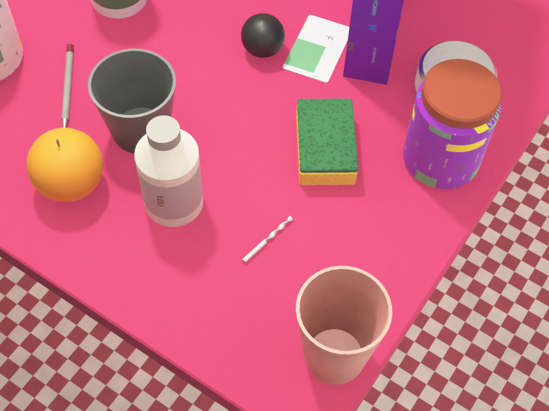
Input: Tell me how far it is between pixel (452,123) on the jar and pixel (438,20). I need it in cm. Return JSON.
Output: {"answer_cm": 25.6}
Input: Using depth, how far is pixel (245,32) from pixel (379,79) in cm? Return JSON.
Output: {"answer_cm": 15.5}
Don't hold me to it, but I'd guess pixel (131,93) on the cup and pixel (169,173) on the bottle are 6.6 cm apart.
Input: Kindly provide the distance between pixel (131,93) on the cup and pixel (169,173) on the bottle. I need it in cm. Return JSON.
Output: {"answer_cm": 16.6}
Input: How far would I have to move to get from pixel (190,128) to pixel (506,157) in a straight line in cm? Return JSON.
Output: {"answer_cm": 33.6}
